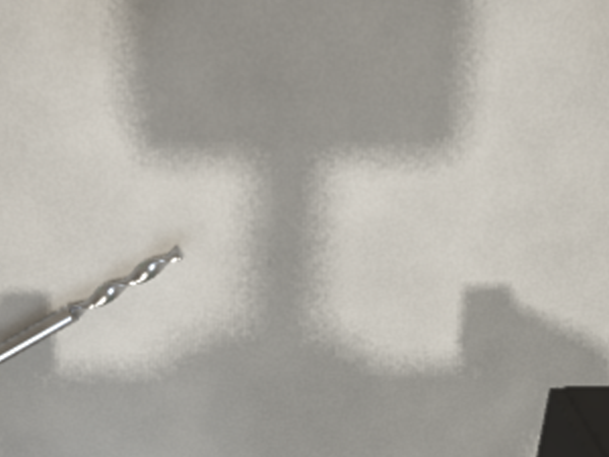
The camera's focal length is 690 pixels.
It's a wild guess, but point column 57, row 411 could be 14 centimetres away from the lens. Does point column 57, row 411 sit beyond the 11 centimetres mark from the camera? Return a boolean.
True

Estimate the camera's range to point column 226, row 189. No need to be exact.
16 centimetres

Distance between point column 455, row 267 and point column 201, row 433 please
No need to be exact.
8 centimetres

